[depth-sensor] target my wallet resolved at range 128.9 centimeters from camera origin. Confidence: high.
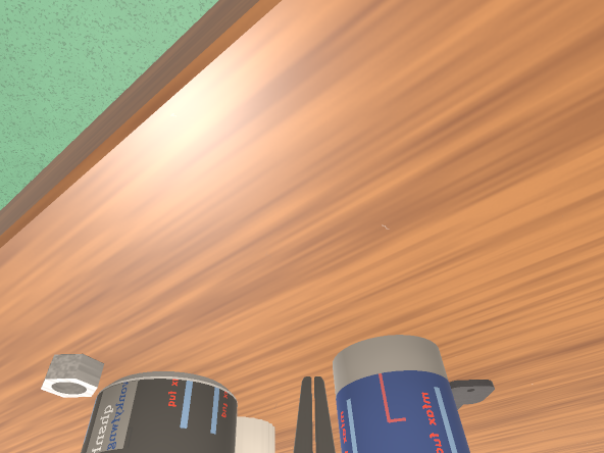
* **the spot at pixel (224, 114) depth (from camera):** 8.7 centimeters
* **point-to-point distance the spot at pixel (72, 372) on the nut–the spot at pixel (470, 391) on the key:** 18.5 centimeters
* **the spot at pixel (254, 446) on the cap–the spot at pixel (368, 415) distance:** 10.2 centimeters
